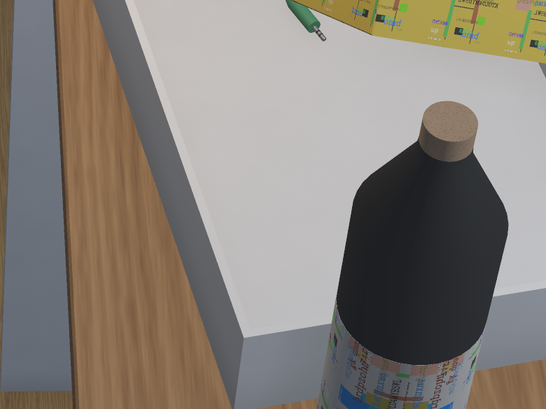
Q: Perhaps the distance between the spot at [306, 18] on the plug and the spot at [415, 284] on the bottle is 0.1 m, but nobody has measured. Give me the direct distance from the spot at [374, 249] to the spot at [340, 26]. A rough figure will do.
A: 0.5 m
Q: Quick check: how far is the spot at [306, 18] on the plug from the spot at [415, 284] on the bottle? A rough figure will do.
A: 0.5 m
